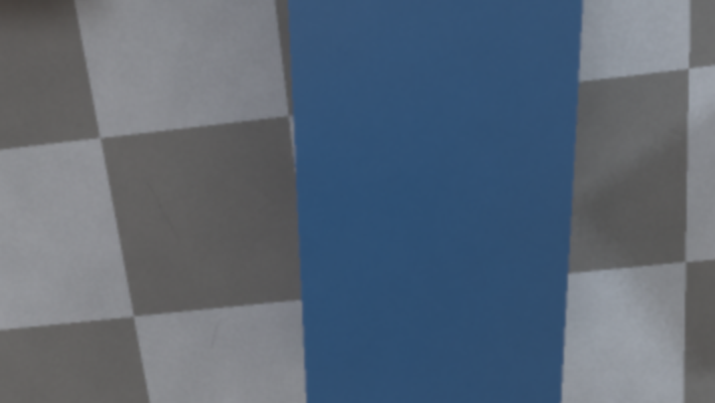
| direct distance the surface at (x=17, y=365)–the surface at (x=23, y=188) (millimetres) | 46 |
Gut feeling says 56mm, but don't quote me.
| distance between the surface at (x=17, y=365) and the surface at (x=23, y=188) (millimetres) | 46 |
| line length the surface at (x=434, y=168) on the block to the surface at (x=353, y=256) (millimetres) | 21 |
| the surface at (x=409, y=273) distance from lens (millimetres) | 135 |
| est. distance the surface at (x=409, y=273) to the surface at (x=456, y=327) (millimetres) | 13 |
